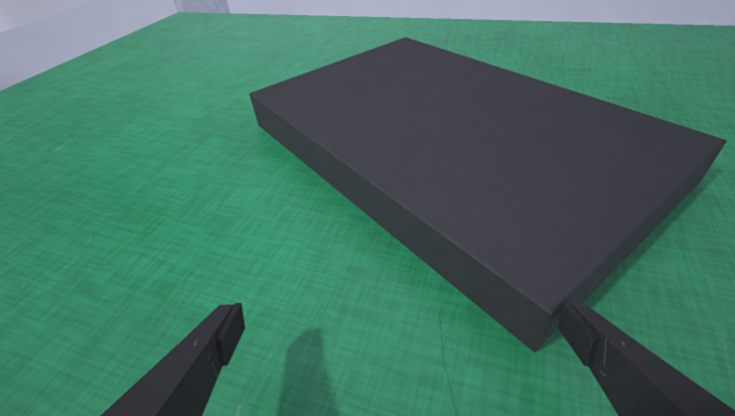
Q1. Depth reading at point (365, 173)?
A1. ~0.184 m

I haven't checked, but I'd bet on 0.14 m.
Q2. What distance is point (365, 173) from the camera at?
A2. ~0.184 m

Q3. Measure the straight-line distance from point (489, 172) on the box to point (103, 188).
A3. ~0.228 m

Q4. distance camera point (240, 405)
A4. ~0.133 m

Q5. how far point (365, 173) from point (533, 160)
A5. ~0.081 m

